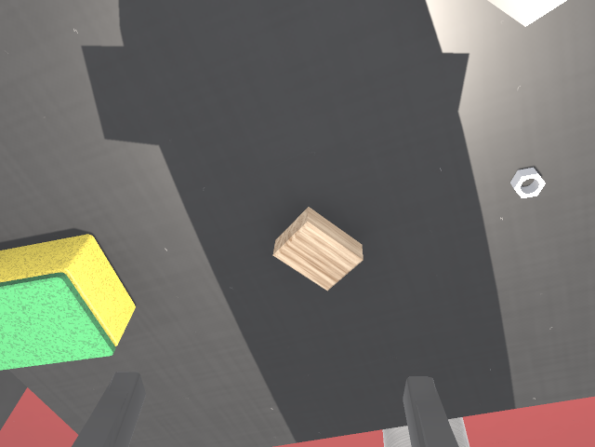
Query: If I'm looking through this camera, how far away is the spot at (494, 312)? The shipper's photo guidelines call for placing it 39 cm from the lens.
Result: 29.4 cm.
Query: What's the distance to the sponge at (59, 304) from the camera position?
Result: 25.6 cm.
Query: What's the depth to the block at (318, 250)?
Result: 25.4 cm.
